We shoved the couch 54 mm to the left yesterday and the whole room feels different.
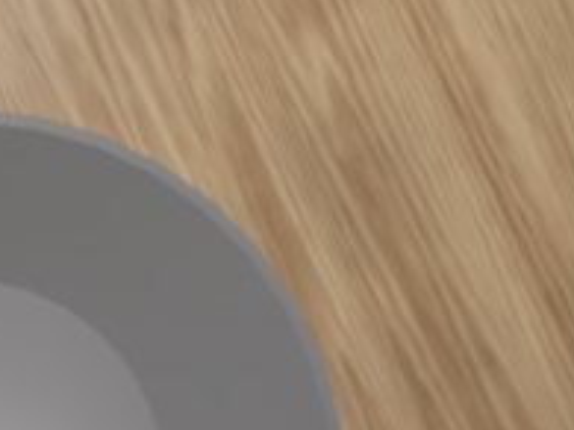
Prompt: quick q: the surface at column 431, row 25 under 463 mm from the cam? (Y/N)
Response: Y

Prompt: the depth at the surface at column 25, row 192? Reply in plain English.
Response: The camera is separated from the surface at column 25, row 192 by 242 mm.

